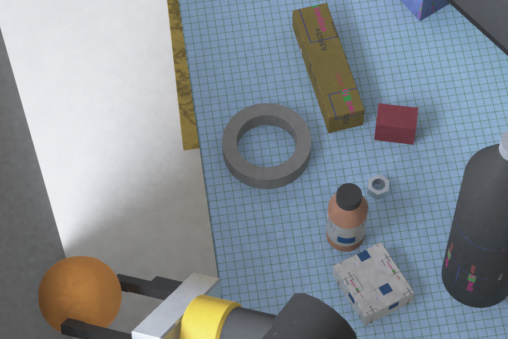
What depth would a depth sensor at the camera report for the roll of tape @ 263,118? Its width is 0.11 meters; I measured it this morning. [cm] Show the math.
Physical span ~ 11.0 cm (as stated)
Edge pixels: (222, 146), (311, 146)
Span in pixels = 311 - 222 = 89 px
Focal length ~ 1450 px
Depth = focal length * physical span / span in pixels = 1450 * 11.0 / 89 = 179.2 cm
